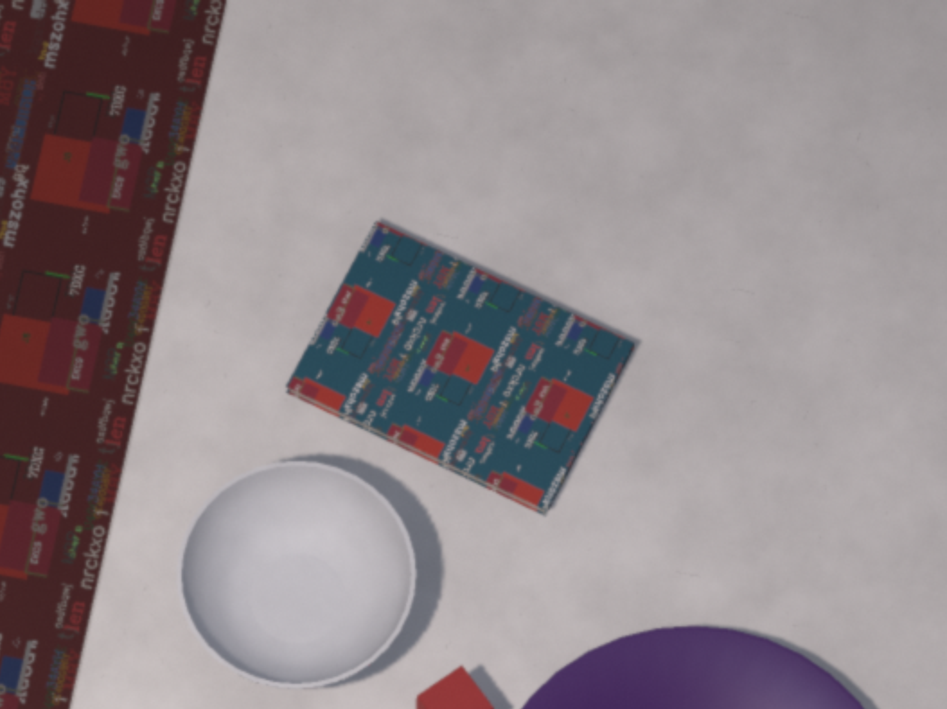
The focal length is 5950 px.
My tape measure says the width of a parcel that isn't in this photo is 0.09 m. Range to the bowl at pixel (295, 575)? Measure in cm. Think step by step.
Real size: about 14.9 cm
Endpoints: (177, 575), (414, 575)
Apparent size = 414 - 177 = 237 px
Depth = focal length * real size / apparent size = 5950 * 14.9 / 237 = 374.1 cm
